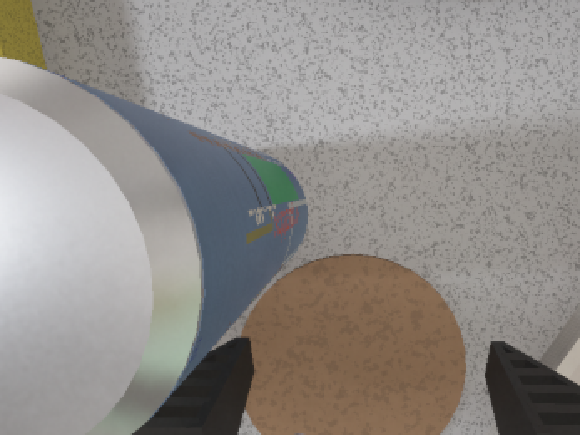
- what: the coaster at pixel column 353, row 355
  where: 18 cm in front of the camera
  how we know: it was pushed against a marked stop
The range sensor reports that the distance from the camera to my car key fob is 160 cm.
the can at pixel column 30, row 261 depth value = 5 cm.
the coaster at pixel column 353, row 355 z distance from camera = 18 cm.
